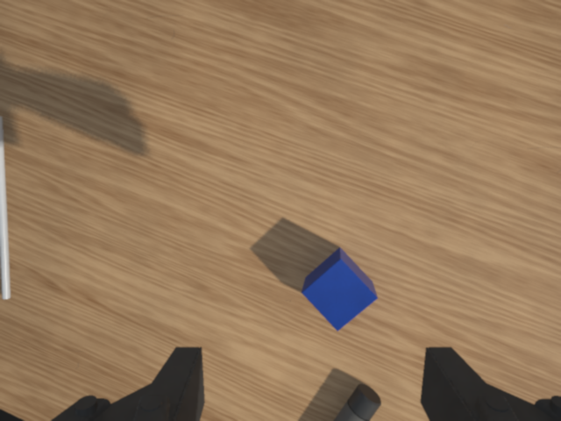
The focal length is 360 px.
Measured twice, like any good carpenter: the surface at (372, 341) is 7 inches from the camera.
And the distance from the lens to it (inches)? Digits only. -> 7
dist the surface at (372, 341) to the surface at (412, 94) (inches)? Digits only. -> 4.6
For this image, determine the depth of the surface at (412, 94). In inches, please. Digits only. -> 6.4
